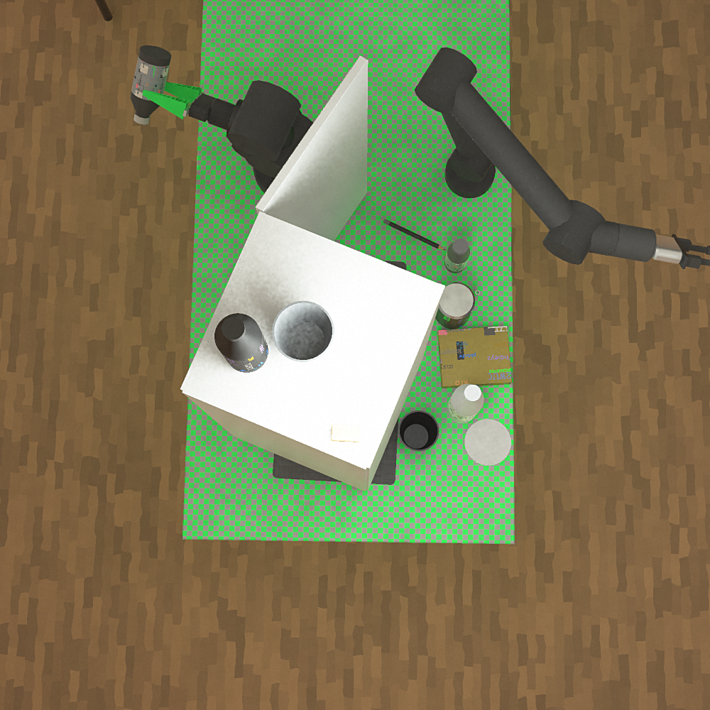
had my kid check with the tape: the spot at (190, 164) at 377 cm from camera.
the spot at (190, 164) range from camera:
377 cm
